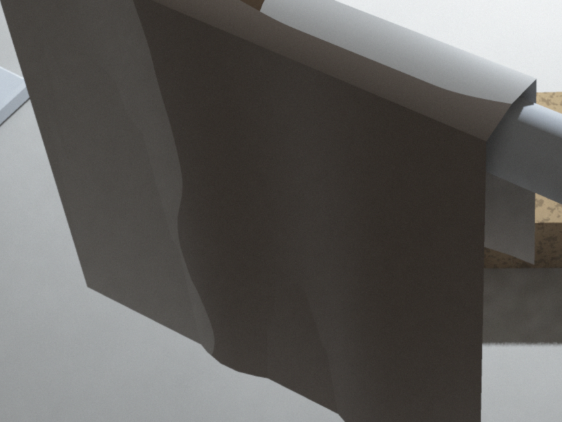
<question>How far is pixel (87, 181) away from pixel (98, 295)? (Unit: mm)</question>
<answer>132</answer>
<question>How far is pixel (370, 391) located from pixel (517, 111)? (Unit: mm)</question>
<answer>154</answer>
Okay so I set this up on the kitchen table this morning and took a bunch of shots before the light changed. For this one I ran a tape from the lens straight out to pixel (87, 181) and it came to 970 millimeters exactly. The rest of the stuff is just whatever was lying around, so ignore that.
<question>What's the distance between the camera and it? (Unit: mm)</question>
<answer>970</answer>
